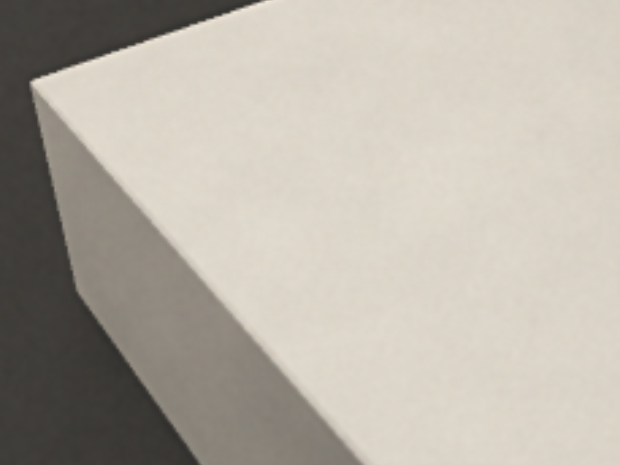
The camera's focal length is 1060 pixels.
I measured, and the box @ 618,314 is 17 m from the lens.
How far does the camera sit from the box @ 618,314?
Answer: About 17.1 centimetres, going by the photo. Is 17 m a typo?
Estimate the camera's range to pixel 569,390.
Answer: about 15.9 centimetres
